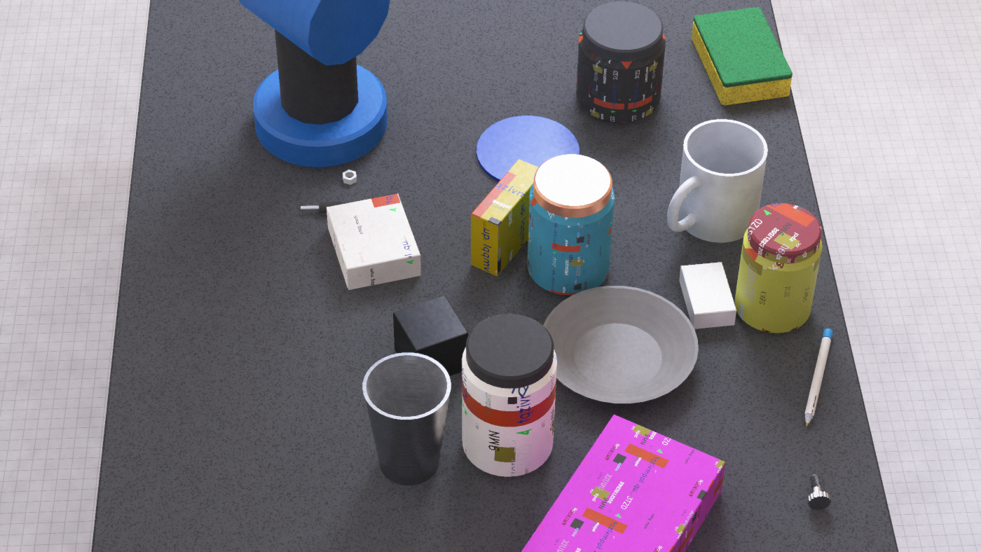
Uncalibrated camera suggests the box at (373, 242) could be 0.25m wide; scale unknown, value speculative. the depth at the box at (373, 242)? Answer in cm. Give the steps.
Actual size: about 7.3 cm
Edge pixels: (335, 249), (412, 233)
Size in pixels = sqrt((412 - 335)^2 + (249 - 233)^2) = 79 px
Focal length: about 2020 px
Distance from the camera = focal length * actual size / size in pixels = 2020 * 7.3 / 79 = 186.7 cm
